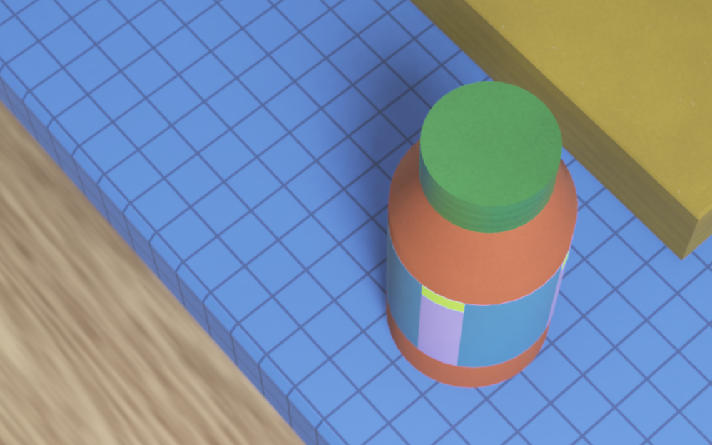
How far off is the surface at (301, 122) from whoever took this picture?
456 mm.

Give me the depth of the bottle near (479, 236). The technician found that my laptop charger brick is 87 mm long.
356 mm.

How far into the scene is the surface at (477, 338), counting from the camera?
392 mm.

